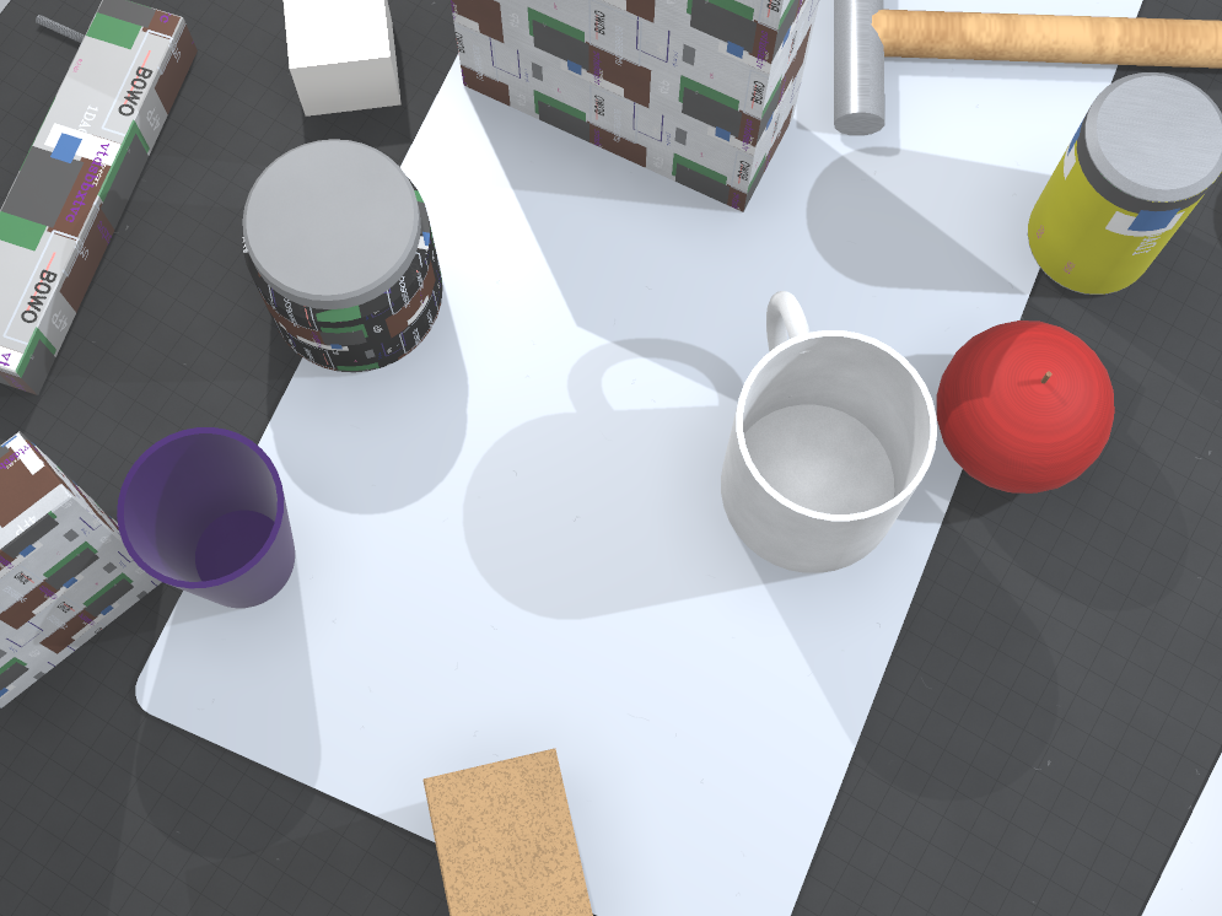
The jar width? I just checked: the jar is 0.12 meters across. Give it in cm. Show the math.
True size ≈ 12.0 cm (as stated)
There's nothing to calculate: the width is 12.0 cm.
